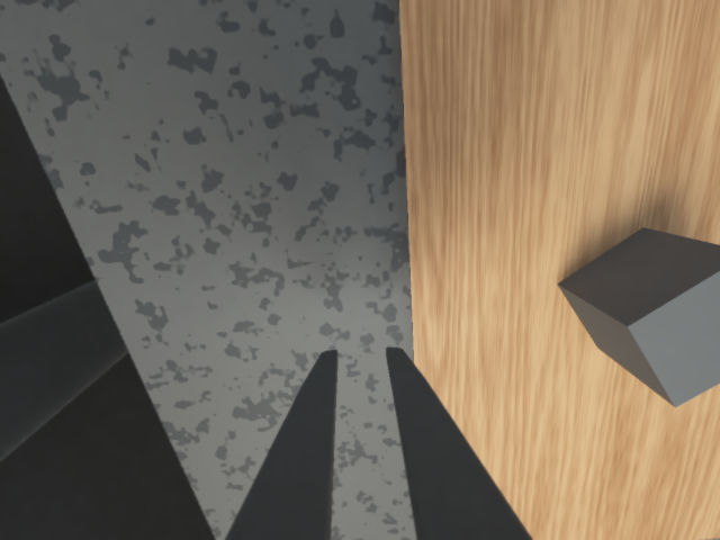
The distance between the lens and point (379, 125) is 13 cm.
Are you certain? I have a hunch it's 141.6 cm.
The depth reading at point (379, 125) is 13 cm.
